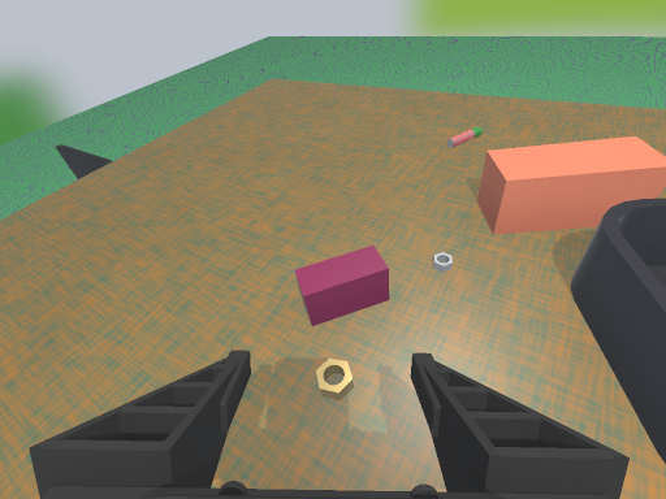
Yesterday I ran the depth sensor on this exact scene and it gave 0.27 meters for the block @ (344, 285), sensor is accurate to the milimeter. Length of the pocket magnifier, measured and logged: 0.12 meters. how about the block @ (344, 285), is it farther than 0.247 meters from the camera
yes

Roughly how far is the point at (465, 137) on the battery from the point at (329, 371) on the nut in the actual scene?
0.382 meters

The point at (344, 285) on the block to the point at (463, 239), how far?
0.148 meters

